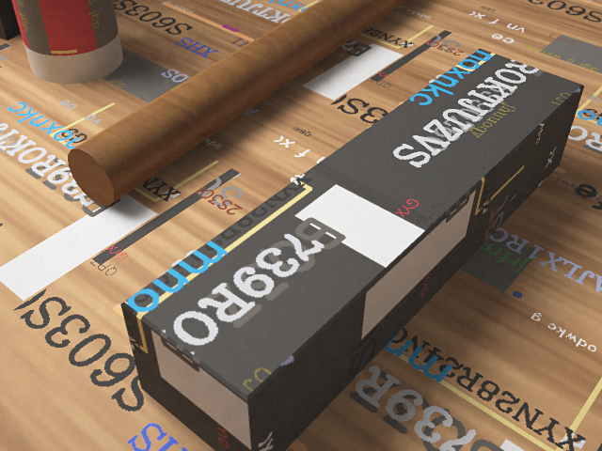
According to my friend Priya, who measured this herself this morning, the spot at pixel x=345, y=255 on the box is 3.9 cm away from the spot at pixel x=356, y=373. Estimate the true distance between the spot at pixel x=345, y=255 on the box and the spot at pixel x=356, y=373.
3.9 cm

